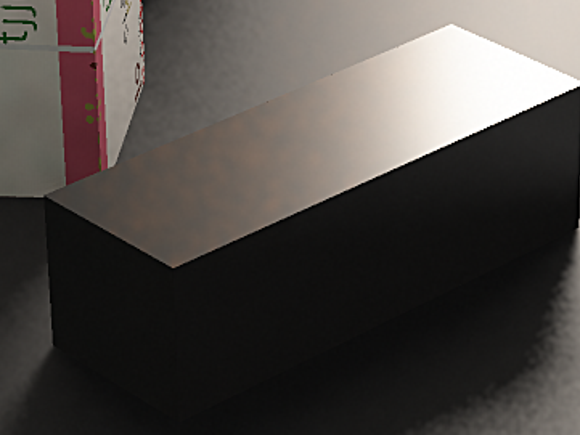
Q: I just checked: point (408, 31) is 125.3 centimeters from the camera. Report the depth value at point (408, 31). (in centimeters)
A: 125.3 centimeters
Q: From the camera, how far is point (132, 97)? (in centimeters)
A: 118.8 centimeters
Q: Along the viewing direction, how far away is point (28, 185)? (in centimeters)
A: 113.1 centimeters
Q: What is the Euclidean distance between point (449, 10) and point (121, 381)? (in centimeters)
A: 31 centimeters
